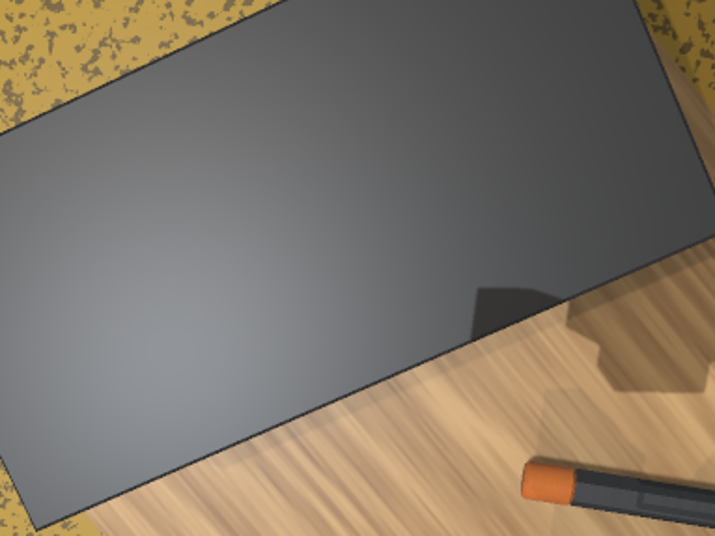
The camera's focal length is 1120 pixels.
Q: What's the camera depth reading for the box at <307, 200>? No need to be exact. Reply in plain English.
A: Around 22 cm.
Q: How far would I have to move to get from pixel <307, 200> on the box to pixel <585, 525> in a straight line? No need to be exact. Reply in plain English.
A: About 14 cm apart.
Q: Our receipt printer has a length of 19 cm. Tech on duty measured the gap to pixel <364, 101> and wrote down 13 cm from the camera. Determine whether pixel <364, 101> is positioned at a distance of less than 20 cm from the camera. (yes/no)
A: yes
